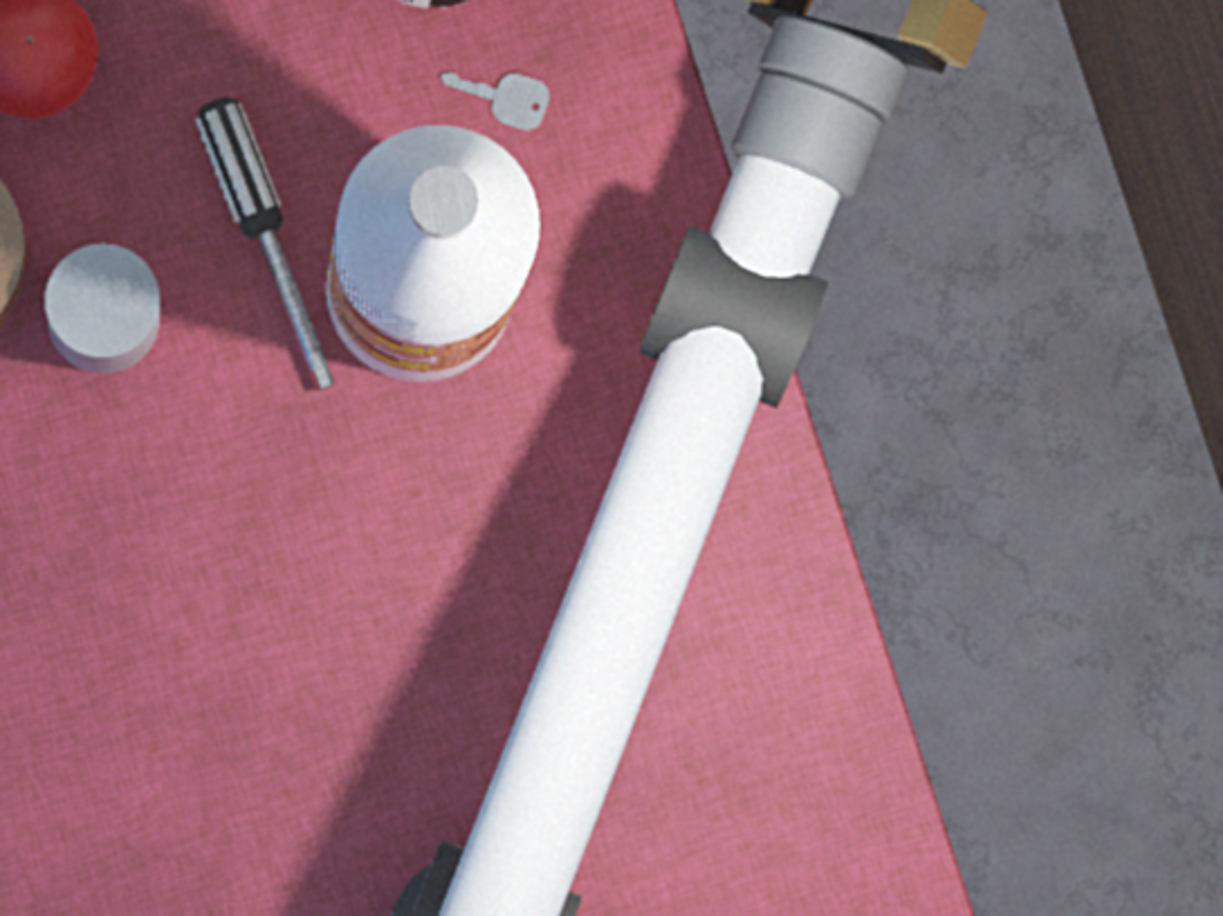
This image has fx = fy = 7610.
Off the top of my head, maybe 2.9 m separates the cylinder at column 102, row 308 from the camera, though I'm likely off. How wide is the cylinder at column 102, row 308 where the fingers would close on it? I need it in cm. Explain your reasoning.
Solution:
Distance ≈ 351.0 cm
Edge pixels: (48, 308), (158, 308)
Size in pixels = 158 − 48 = 110 px
True size = distance × size in pixels / focal length = 351.0 × 110 / 7610 = 5.1 cm
